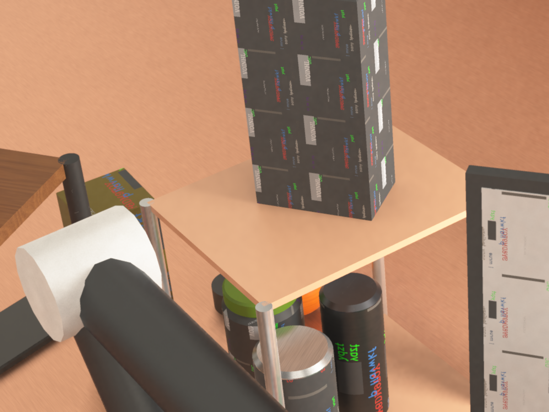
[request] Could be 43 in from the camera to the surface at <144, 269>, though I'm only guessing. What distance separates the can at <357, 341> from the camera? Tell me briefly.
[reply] The depth is 44 in.
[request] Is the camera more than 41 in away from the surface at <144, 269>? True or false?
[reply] False.
